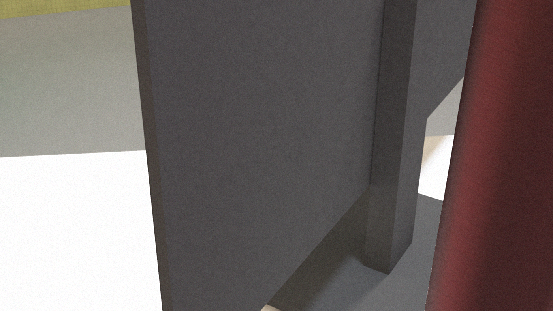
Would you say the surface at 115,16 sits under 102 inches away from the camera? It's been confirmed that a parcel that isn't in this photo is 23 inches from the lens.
No.
